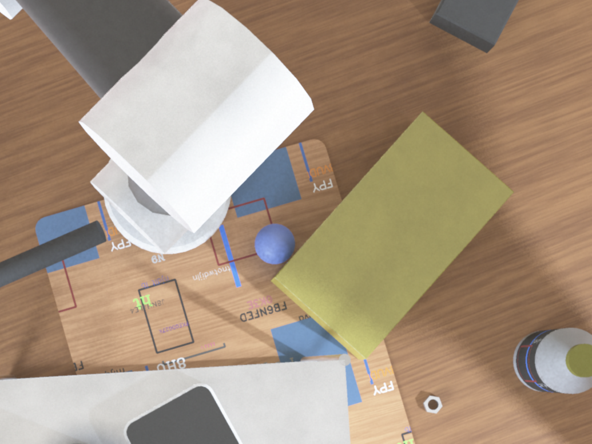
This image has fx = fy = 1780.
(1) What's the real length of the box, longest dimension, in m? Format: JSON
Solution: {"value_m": 0.22}
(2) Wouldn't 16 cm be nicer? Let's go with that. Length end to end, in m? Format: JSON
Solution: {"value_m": 0.22}
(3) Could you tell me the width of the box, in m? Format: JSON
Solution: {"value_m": 0.12}
